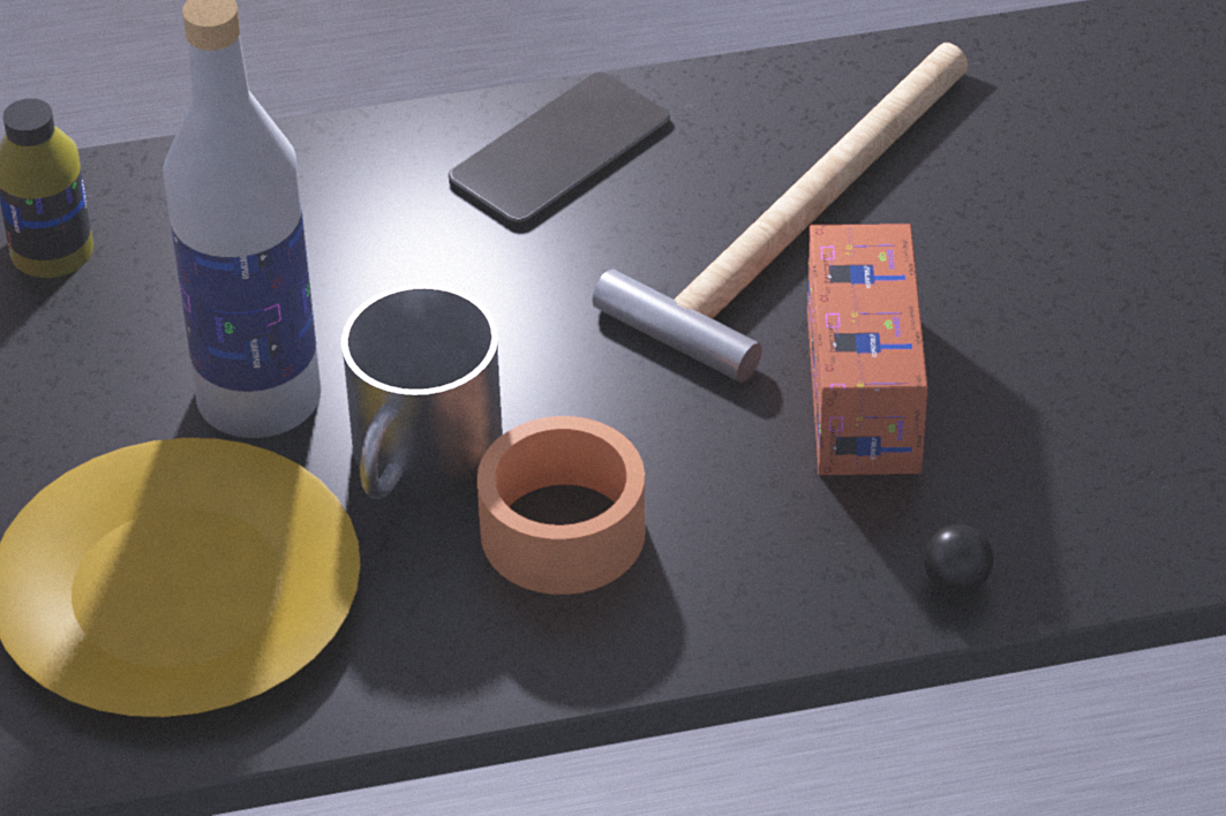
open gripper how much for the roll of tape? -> 0.1 meters
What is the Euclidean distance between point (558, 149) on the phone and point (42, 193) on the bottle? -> Looks like 0.3 meters.
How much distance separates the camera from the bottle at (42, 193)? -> It's roughly 2.1 meters from the lens.
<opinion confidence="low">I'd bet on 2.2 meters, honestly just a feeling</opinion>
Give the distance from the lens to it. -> I'd say 2.1 meters.
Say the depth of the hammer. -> It's roughly 2.1 meters from the lens.
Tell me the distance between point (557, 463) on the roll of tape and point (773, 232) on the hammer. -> It comes to 0.2 meters.
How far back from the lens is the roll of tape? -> Somewhere near 2 meters.
